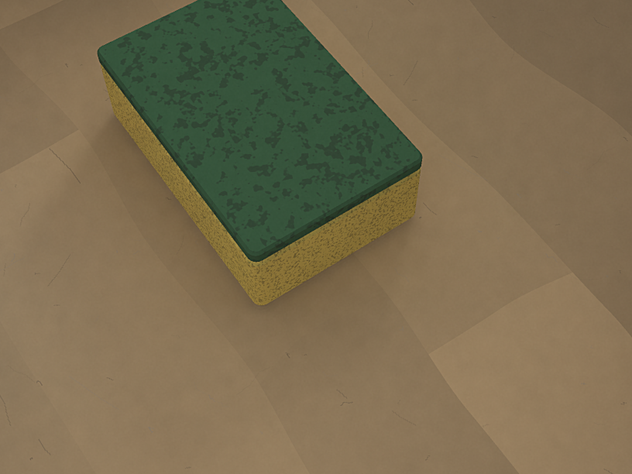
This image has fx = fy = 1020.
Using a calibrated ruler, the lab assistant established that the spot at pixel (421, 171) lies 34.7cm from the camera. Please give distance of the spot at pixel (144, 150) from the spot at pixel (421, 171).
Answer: approximately 9.5cm
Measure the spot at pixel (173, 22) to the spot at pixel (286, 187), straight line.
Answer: approximately 7.7cm
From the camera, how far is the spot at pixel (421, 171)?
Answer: 34.7cm
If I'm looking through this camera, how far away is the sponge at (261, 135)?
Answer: approximately 31.4cm
